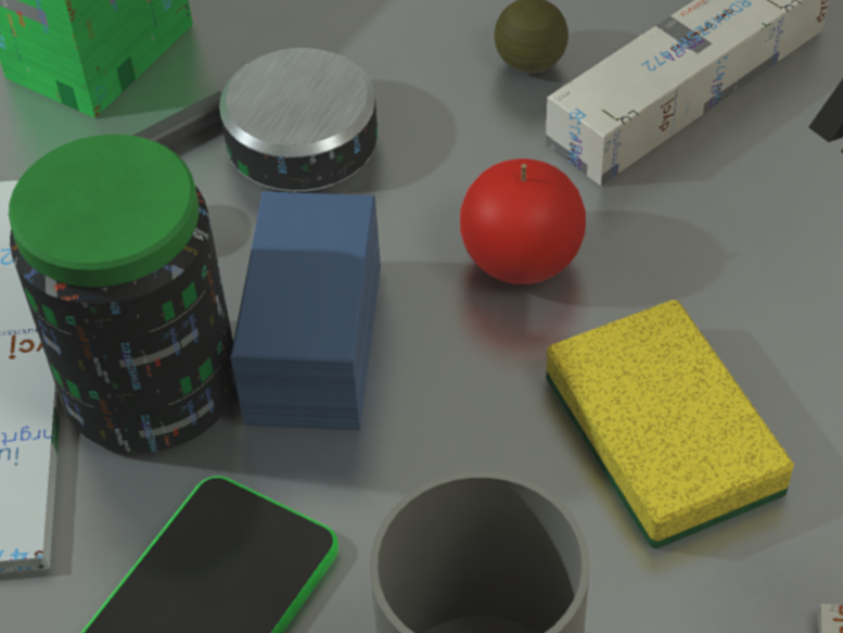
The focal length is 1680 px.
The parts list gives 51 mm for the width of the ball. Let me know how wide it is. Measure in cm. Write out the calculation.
True span = 5.1 cm (as stated)
There's nothing to calculate: the width is 5.1 cm.
